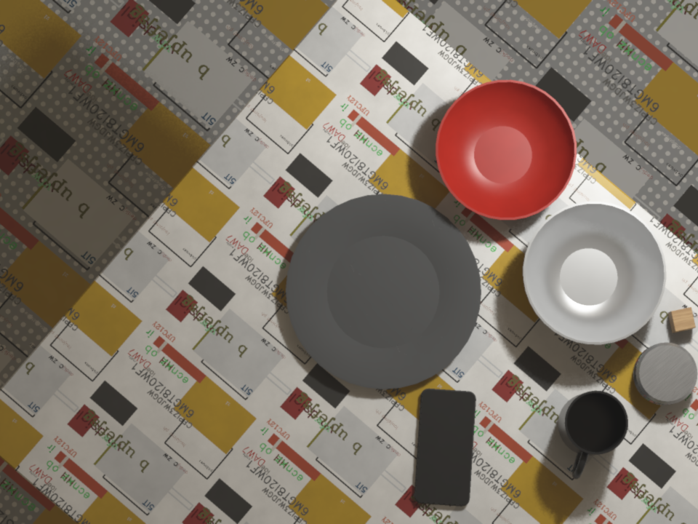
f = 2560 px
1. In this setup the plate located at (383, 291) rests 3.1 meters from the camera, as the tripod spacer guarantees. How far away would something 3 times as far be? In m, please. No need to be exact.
9.3 meters.
